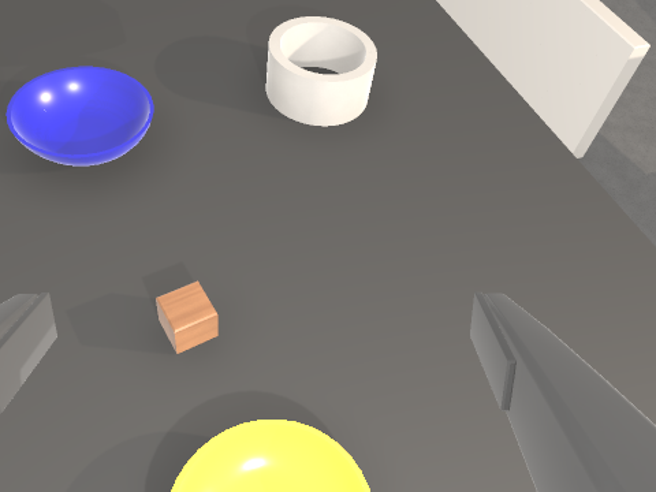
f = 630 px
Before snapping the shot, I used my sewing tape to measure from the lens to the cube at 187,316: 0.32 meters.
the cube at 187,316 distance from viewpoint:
0.32 meters.
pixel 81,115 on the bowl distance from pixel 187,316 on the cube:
0.19 meters.
